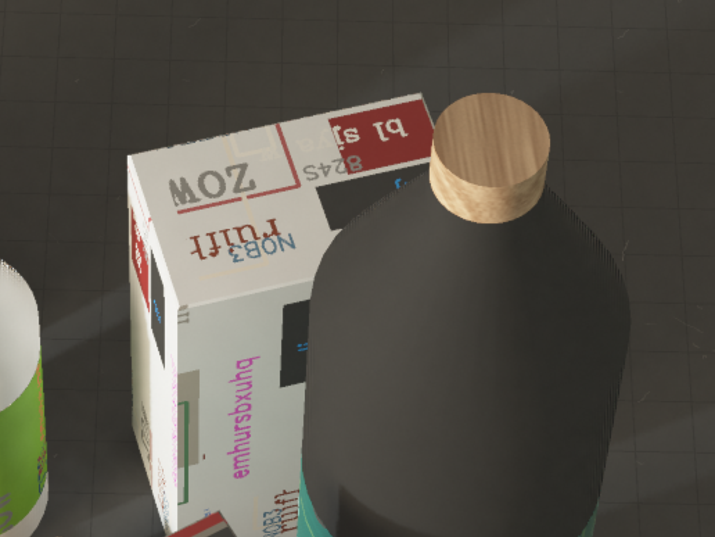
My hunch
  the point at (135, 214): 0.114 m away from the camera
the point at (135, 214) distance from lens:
1.097 m
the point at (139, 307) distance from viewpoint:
1.133 m
